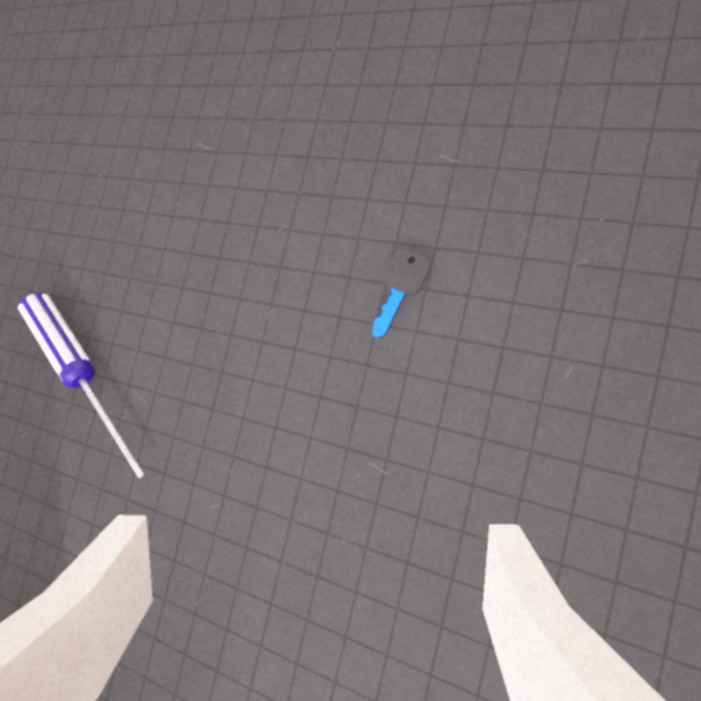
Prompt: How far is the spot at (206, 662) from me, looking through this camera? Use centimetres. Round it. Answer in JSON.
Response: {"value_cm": 31}

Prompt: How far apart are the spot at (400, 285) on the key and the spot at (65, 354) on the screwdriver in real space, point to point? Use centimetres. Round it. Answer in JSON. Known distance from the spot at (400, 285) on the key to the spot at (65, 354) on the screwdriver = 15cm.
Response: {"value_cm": 15}

